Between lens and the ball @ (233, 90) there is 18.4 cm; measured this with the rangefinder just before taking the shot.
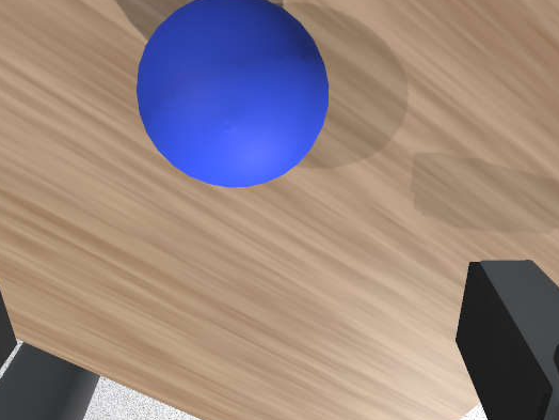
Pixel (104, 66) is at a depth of 26 cm.
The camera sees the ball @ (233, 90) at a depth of 18.4 cm.
